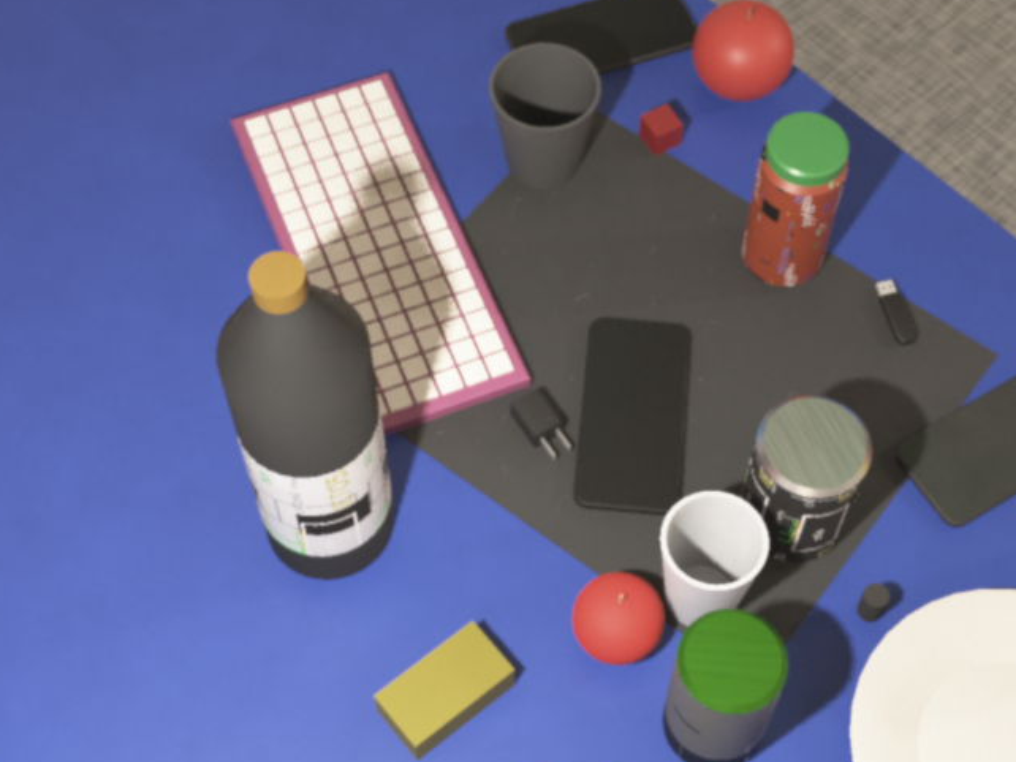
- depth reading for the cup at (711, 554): 45.9 inches
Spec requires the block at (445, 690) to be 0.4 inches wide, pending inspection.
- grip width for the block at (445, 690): 1.9 inches
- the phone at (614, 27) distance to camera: 55.5 inches
